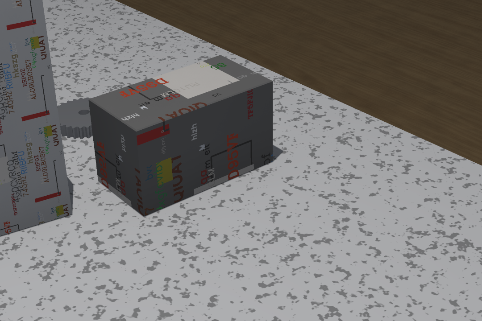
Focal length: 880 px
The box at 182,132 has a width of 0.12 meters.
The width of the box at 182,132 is 0.12 meters.
